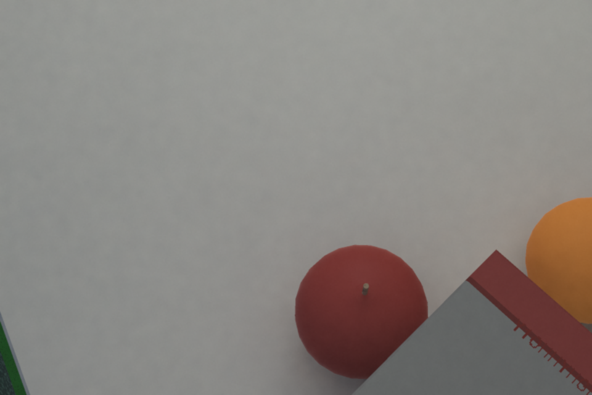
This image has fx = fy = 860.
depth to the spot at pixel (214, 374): 0.44 m
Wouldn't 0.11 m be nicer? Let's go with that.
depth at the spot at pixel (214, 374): 0.44 m
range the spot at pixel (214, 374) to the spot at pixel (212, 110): 0.16 m
